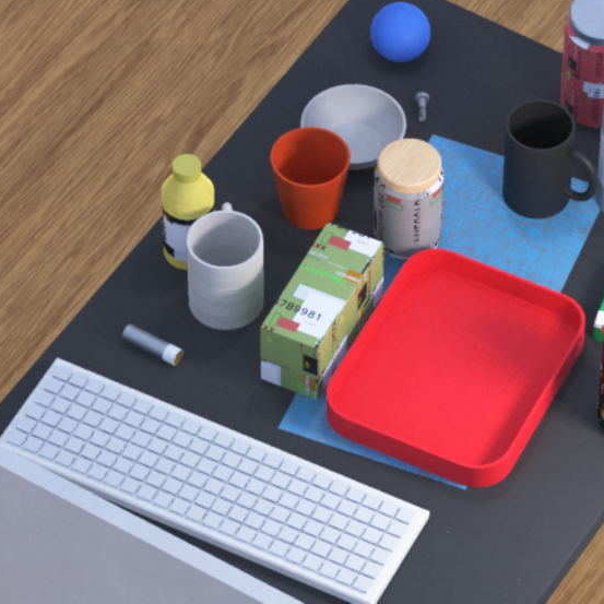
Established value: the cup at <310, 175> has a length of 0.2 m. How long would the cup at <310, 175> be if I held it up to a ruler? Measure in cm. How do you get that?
Physical span ~ 20.0 cm, as given
Answer: 20.0 cm
